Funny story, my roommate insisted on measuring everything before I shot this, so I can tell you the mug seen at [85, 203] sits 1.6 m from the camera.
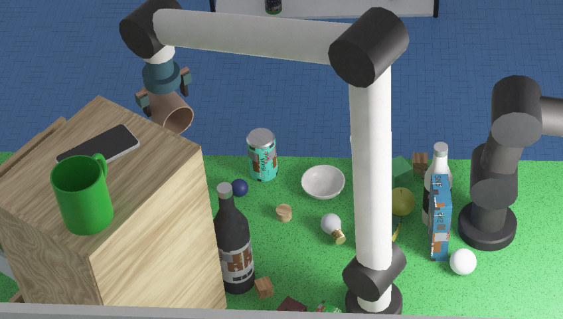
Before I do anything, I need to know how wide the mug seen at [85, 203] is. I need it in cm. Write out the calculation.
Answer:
Distance ≈ 160.0 cm (given)
Edges: (56, 199), (108, 191)
Span in pixels = sqrt((108 - 56)^2 + (199 - 191)^2) = 53 px
Focal length ≈ 1010 px
Physical span = distance * span in pixels / focal length = 160.0 * 53 / 1010 = 8.4 cm
